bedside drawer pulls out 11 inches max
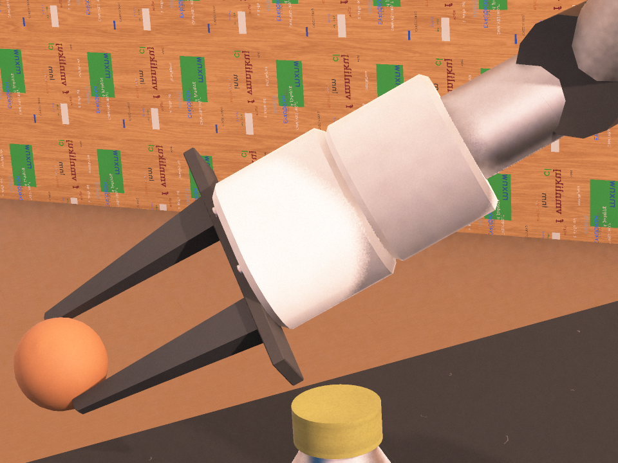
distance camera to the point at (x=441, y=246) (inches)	133
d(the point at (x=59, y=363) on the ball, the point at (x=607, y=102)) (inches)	10
